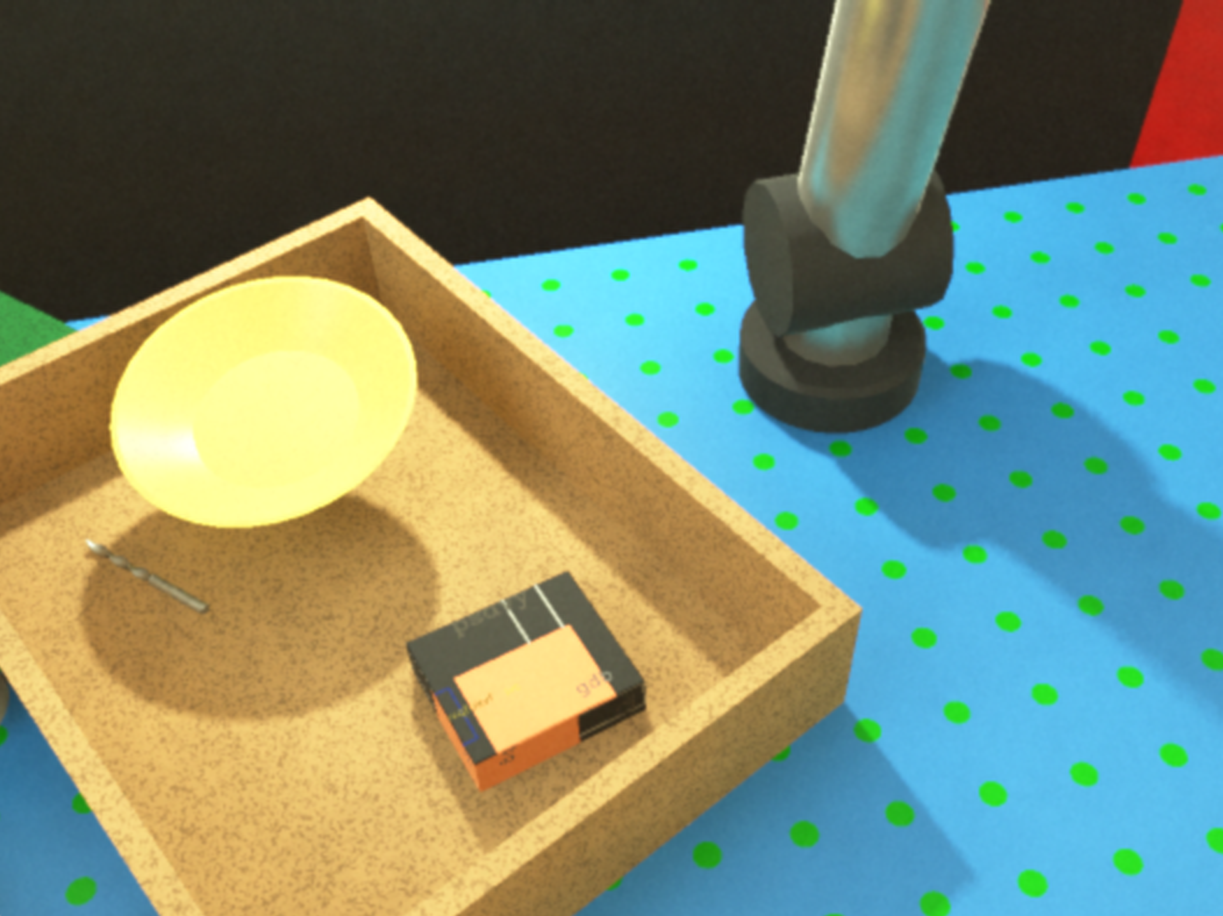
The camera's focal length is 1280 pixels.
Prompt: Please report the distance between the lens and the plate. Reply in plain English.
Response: Roughly 66.3 centimetres from the viewpoint.

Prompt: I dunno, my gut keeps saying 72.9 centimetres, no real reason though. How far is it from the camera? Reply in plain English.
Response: It's about 66.3 centimetres away.

